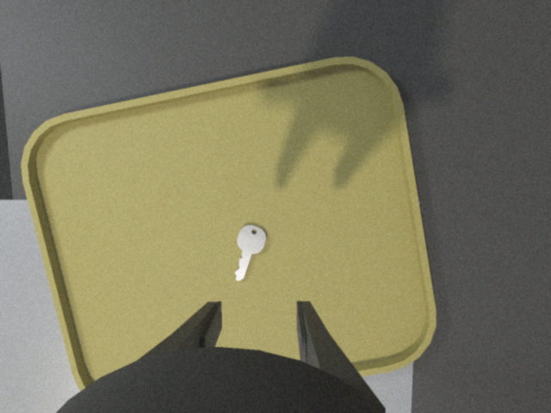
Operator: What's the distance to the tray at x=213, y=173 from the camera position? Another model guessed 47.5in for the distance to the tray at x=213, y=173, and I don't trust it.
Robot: 9.9in
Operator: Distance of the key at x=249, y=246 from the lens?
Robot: 9.9in
